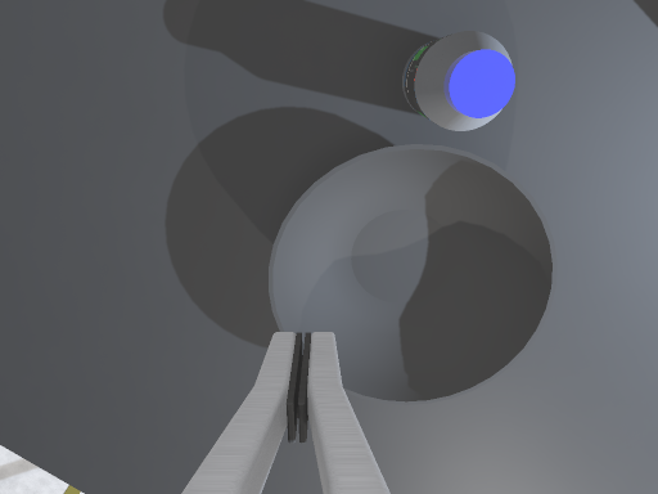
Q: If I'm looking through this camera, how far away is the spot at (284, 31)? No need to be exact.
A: That's 31 centimetres.
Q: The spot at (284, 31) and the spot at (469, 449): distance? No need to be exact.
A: That's roughly 39 centimetres.
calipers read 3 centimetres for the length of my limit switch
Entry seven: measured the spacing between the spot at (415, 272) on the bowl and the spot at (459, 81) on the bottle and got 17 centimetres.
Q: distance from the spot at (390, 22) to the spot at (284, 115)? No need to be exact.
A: It comes to 9 centimetres.
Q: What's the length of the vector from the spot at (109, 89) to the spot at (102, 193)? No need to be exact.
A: Straight line: 7 centimetres.
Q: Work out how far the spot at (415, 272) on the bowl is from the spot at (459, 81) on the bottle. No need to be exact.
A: Based on your figure, 17 centimetres.
